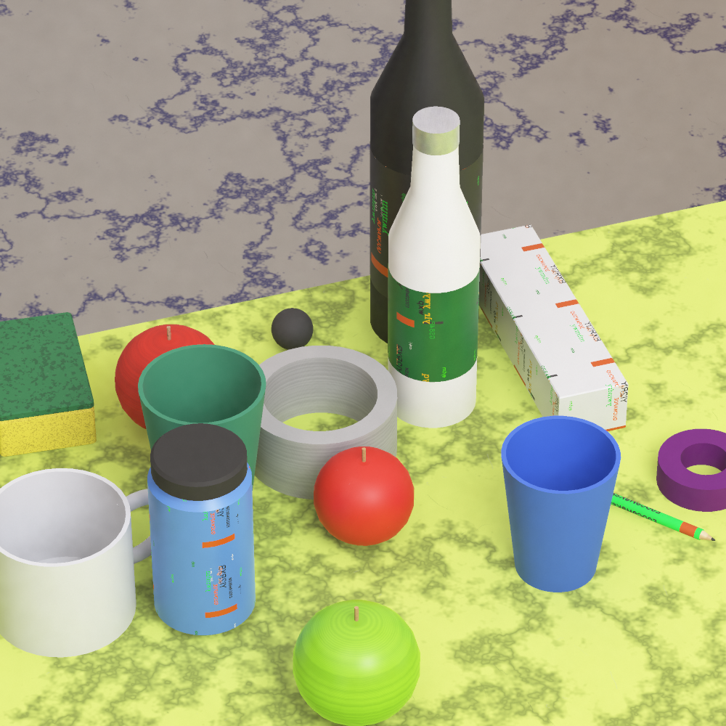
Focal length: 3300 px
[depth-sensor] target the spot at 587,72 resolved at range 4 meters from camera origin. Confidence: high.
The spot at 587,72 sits 4 meters from the camera.
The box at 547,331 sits 2.23 meters from the camera.
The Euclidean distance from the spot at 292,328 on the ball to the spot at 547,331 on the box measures 0.18 meters.
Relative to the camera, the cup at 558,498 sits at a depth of 2.02 meters.
